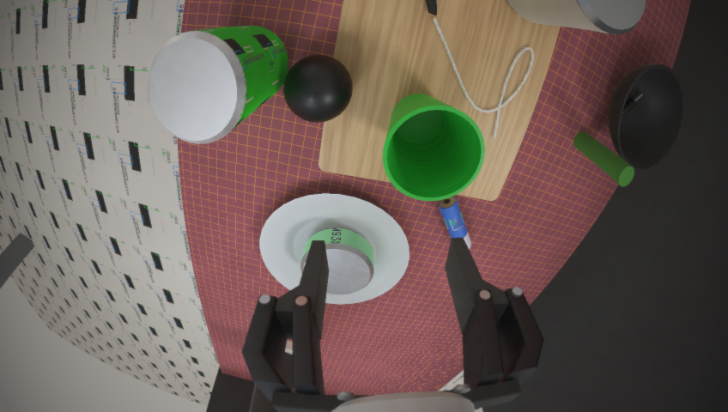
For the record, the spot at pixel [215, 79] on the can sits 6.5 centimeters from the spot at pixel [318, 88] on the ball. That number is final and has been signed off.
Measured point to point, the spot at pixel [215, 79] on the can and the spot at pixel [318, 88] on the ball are 6.5 centimeters apart.
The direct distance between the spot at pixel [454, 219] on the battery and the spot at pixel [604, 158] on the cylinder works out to 14.6 centimeters.
